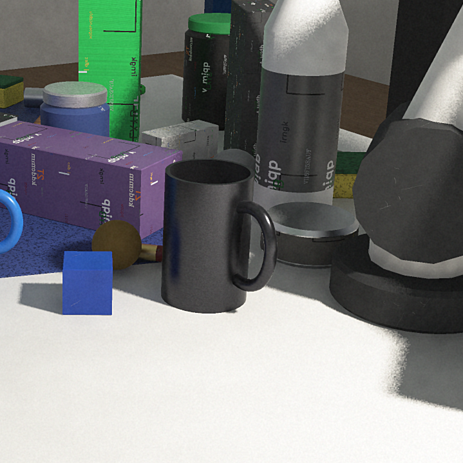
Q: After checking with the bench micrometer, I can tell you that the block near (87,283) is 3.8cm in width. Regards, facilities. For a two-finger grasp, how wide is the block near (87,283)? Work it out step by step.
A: Actual size ≈ 3.8 cm, as given
There's nothing to calculate: the width is 3.8 cm.
